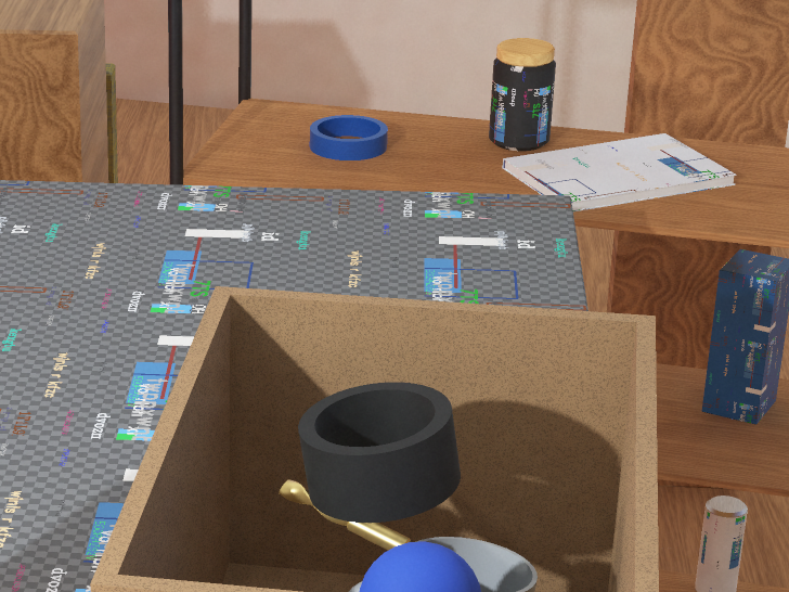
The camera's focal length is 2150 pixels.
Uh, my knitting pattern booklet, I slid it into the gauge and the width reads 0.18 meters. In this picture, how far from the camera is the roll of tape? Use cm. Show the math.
Actual size: about 9.4 cm
Opposite edges: (305, 465), (456, 439)
Size in the image = sqrt((456 - 305)^2 + (465 - 439)^2) = 153 px
Distance = focal length * actual size / size in the image = 2150 * 9.4 / 153 = 132.1 cm
